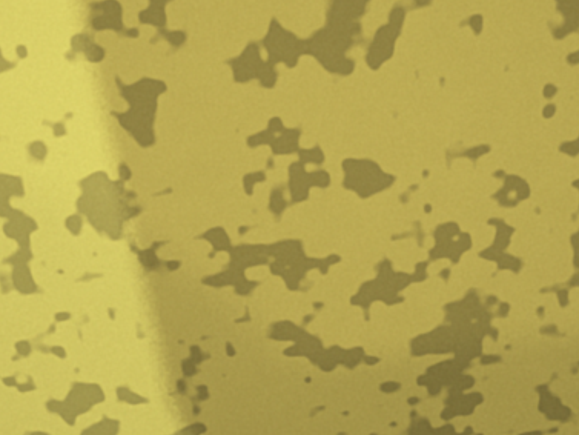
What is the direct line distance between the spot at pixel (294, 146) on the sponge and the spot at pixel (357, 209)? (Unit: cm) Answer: 0.5 cm.
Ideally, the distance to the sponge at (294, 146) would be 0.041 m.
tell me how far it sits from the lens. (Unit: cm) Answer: 3.8 cm.
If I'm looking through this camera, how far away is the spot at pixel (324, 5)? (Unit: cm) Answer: 3.5 cm.
